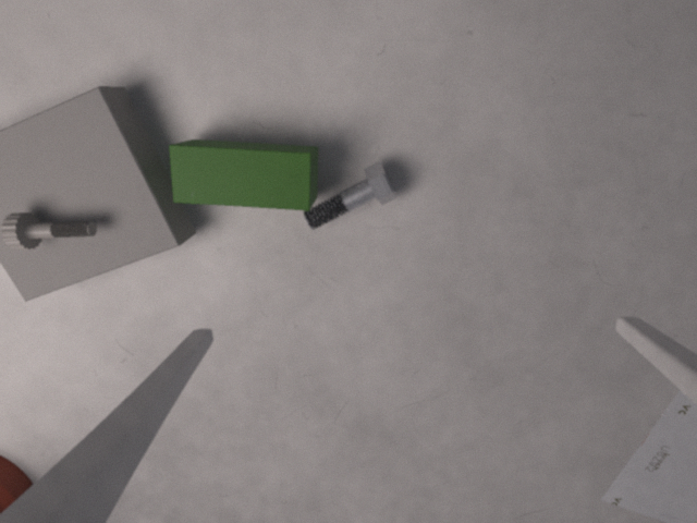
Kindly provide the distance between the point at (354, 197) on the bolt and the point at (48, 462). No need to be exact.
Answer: 30cm
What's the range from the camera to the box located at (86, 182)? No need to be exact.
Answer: 24cm
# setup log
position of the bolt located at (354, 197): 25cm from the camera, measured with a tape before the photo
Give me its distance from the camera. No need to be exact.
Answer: 25cm
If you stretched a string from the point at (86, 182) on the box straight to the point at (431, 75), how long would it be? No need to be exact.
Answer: 19cm
